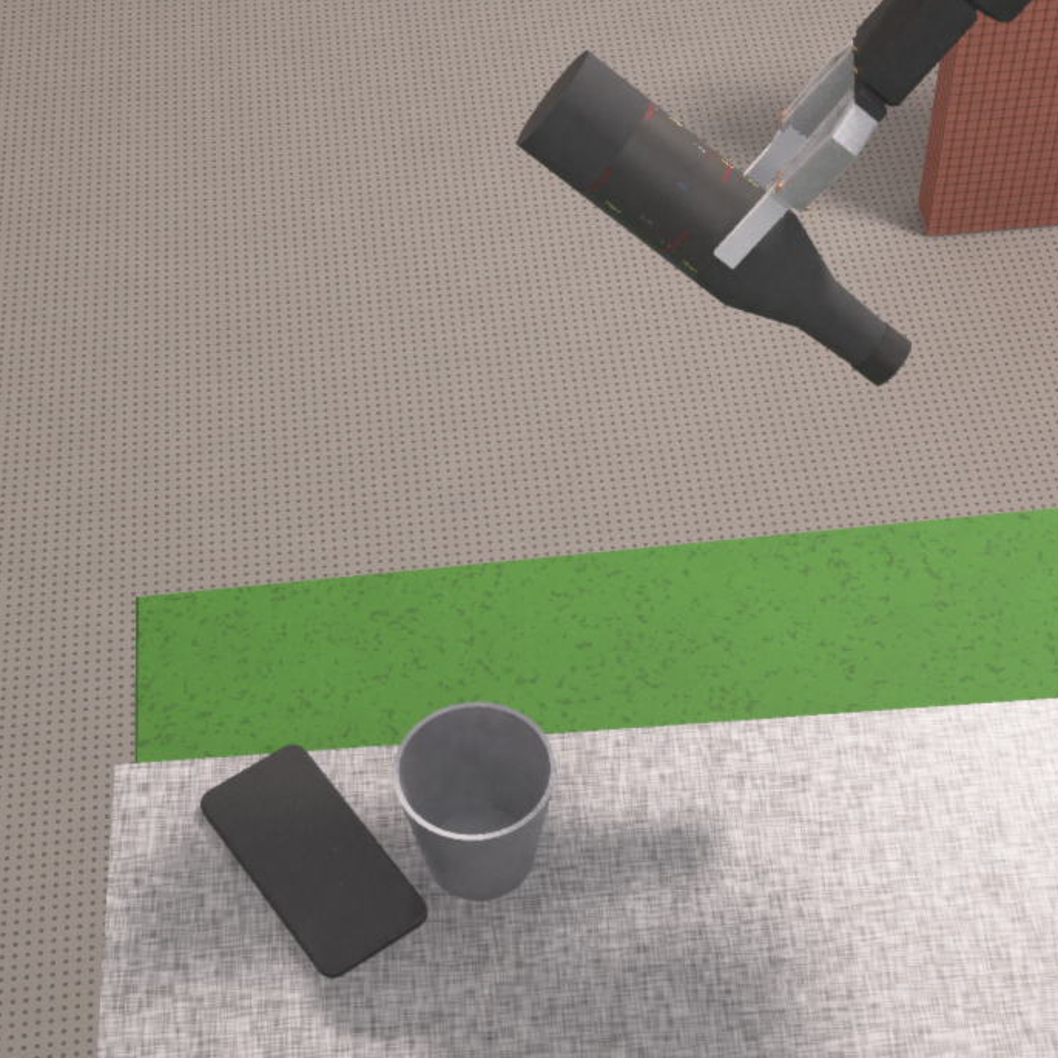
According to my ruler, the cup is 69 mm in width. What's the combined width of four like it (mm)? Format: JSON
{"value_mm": 276}
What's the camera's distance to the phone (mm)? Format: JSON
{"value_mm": 977}
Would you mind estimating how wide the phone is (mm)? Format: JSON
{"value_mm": 53}
